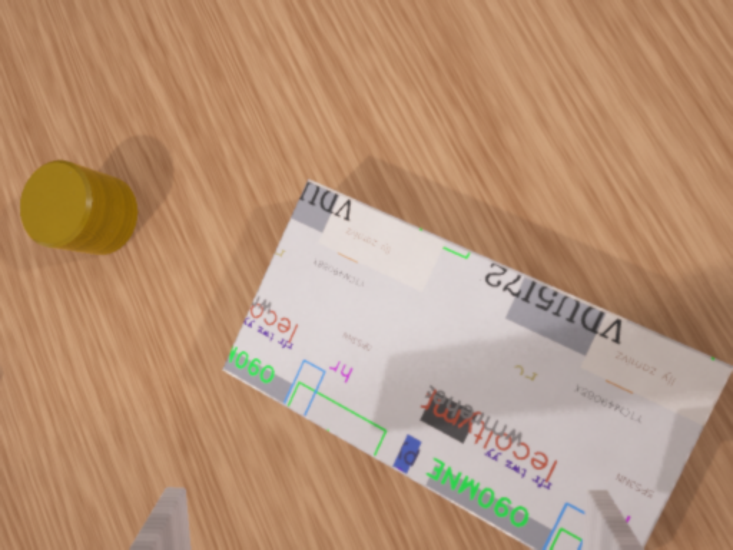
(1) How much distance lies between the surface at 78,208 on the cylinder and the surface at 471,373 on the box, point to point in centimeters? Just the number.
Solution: 15.2
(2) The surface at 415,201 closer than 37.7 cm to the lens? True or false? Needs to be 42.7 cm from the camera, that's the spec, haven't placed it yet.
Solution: true
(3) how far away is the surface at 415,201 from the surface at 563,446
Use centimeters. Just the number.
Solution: 9.4
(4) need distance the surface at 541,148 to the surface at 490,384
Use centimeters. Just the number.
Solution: 8.2
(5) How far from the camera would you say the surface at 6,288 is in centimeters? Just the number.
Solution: 26.7
